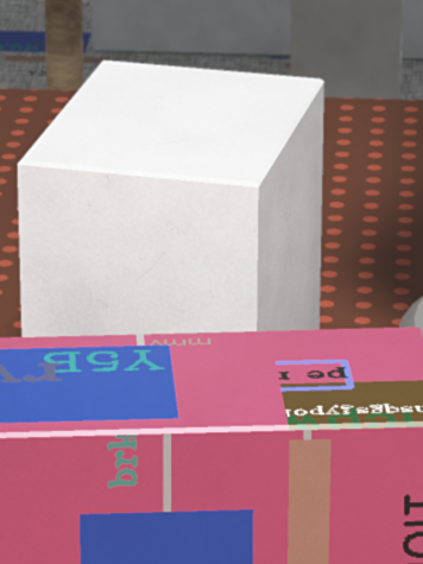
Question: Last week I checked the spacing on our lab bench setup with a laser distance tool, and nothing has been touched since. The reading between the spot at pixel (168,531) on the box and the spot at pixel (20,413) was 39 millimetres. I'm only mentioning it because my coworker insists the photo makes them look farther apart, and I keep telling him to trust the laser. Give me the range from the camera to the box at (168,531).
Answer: approximately 632 millimetres

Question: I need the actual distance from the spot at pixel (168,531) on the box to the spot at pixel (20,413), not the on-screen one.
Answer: 39 millimetres

